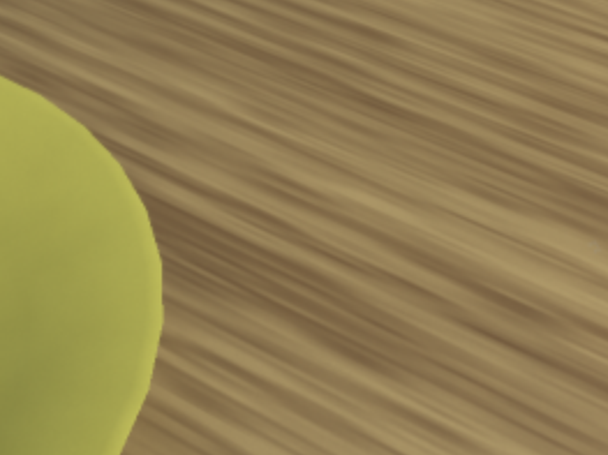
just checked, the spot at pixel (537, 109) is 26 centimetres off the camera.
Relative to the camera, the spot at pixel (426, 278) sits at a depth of 22 centimetres.
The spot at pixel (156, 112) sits 25 centimetres from the camera.
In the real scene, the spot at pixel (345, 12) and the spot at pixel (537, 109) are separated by 6 centimetres, point to point.
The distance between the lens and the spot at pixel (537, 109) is 26 centimetres.
